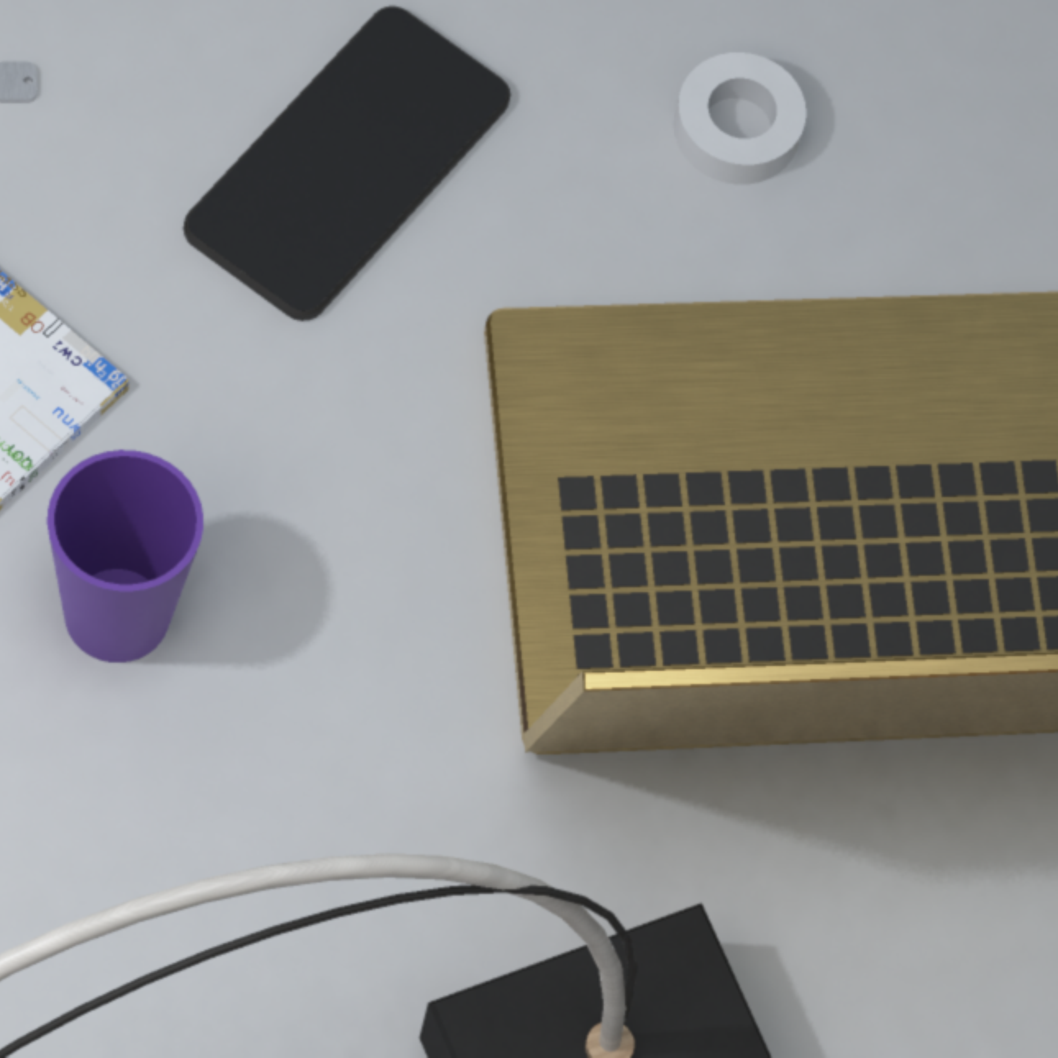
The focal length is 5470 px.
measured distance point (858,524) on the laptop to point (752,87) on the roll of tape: 0.22 m
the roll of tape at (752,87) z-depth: 2.52 m
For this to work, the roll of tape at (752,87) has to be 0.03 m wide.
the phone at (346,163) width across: 0.08 m
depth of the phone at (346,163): 2.48 m
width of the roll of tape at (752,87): 0.06 m
